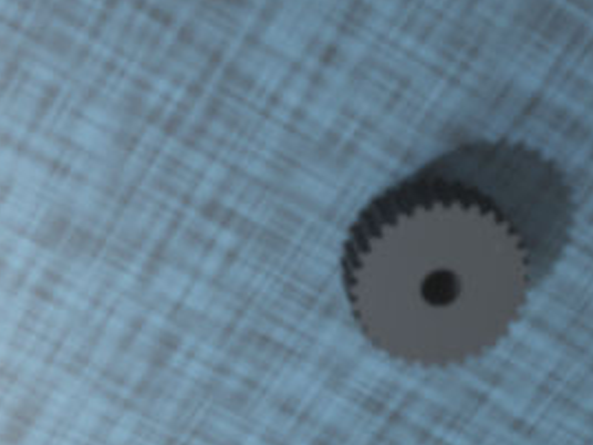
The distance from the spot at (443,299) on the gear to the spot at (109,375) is 110 millimetres.
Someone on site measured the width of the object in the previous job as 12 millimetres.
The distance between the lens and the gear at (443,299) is 439 millimetres.
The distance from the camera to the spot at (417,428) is 477 millimetres.
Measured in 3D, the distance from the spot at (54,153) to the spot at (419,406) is 148 millimetres.
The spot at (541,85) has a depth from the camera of 438 millimetres.
